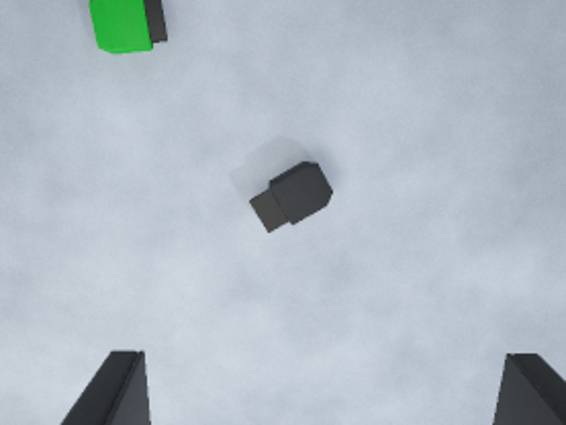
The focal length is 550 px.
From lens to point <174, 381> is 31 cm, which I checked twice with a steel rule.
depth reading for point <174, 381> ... 31 cm
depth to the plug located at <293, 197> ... 27 cm
